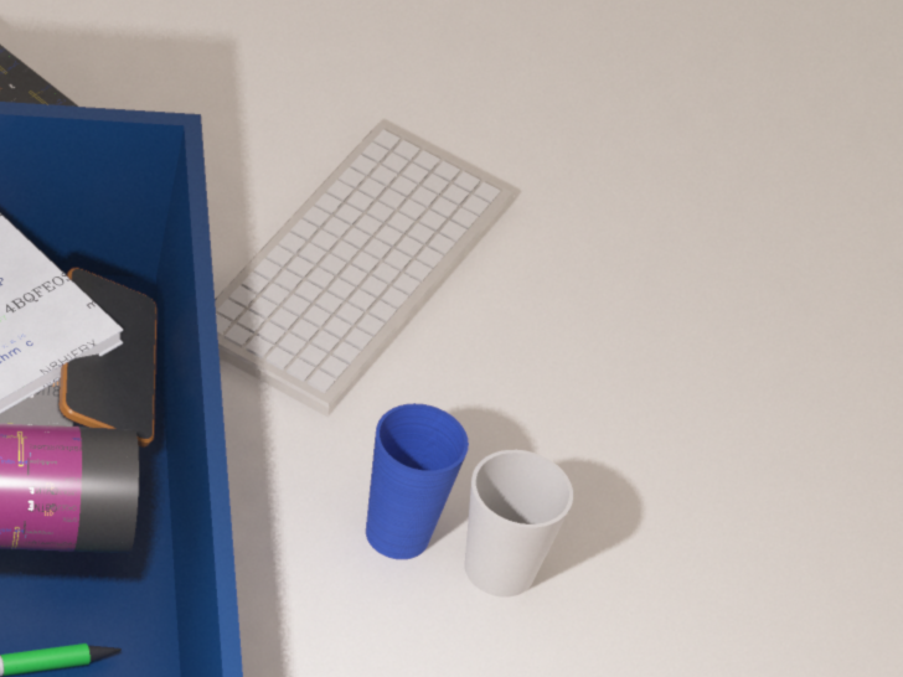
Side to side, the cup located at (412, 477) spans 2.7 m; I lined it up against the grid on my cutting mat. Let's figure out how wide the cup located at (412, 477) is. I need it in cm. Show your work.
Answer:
2.7 m can't be right, so I'll go by the picture.
Depth: about 310.8 cm
Opposite edges: (371, 477), (452, 486)
Apparent span = sqrt((452 - 371)^2 + (486 - 477)^2) = 81 px
Focal length: about 4250 px
Real span = depth * apparent span / focal length = 310.8 * 81 / 4250 = 5.9 cm
